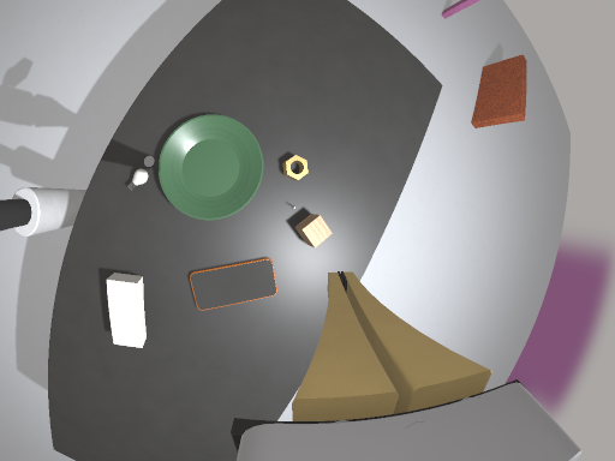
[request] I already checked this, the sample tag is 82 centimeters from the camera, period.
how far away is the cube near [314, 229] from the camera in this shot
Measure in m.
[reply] Estimated at 0.437 m.
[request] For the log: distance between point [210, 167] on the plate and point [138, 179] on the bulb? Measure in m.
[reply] About 0.122 m.
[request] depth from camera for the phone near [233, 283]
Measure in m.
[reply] I'd say 0.43 m.
